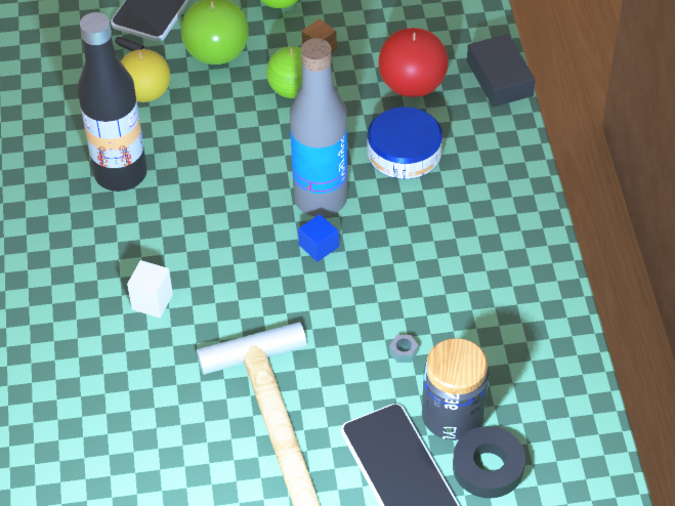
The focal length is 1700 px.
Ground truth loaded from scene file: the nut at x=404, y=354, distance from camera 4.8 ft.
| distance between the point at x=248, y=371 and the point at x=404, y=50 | 1.2 ft |
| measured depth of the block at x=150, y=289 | 4.8 ft |
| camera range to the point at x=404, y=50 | 5.3 ft |
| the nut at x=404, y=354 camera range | 4.8 ft |
